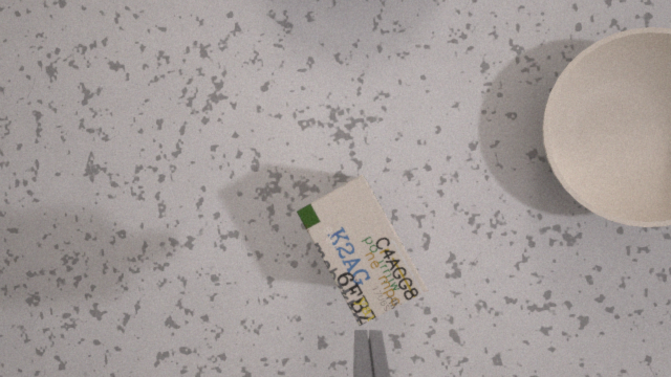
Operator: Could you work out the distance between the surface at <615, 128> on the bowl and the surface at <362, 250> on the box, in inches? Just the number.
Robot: 7.4
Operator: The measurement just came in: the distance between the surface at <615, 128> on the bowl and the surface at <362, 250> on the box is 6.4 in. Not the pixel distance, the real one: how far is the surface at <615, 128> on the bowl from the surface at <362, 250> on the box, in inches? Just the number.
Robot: 6.4
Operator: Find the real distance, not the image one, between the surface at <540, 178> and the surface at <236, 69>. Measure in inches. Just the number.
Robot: 7.6
